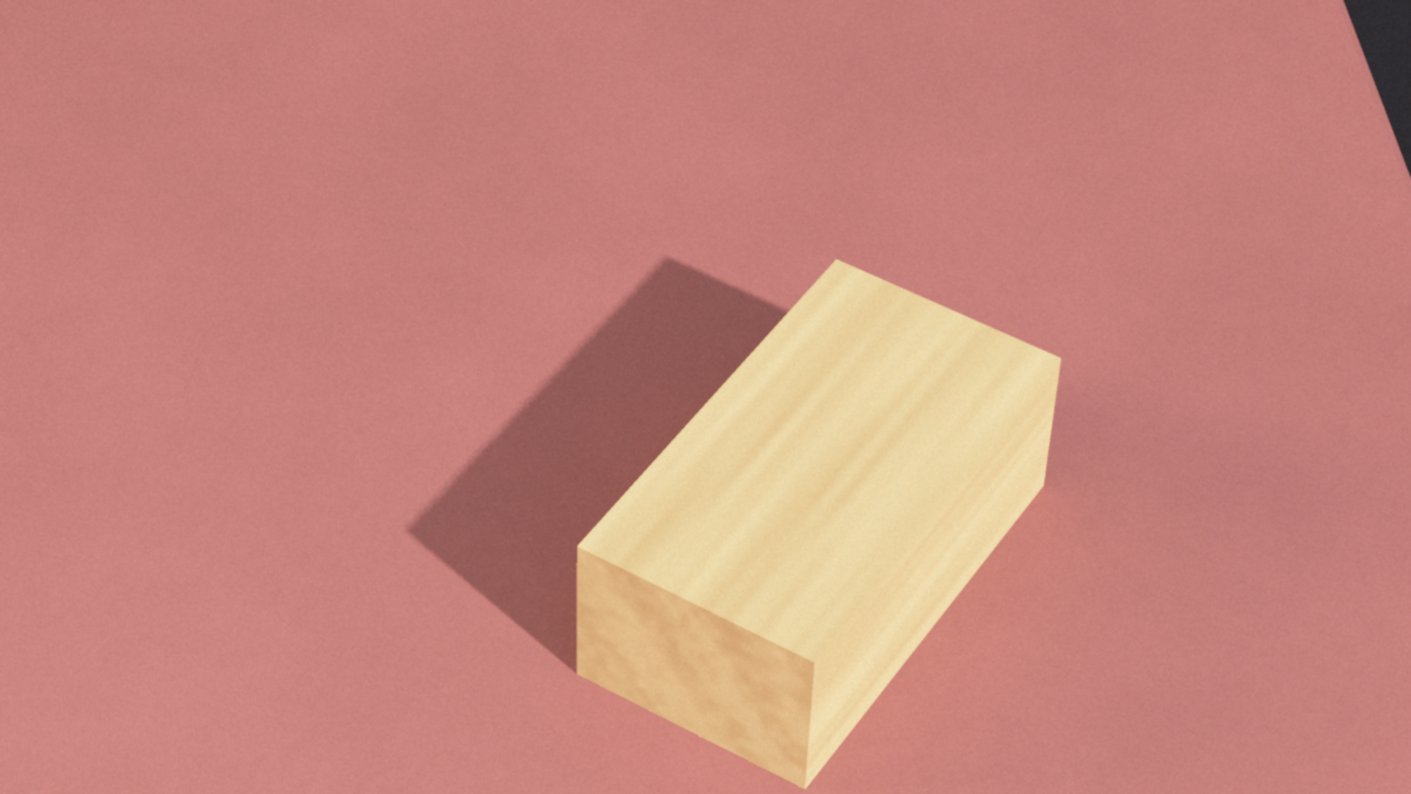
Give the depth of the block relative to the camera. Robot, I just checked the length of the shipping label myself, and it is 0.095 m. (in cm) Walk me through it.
Actual size ≈ 7.0 cm
Edge pixels: (656, 712), (967, 316)
Size in the image = √((967 - 656)² + (712 - 316)²) = 504 px
Focal length ≈ 3530 px
Depth = focal length · actual size / size in the image = 3530 · 7.0 / 504 = 49.0 cm
